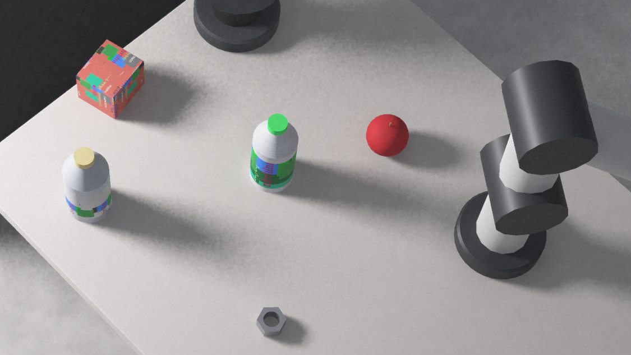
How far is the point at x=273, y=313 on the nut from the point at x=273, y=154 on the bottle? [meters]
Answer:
Roughly 0.24 m.
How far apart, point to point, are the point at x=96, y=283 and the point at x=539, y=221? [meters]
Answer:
Around 0.67 m, point to point.
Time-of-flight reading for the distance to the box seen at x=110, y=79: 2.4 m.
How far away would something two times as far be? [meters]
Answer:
It works out to 4.8 m.
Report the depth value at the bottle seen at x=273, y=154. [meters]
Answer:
It's 2.3 m away.
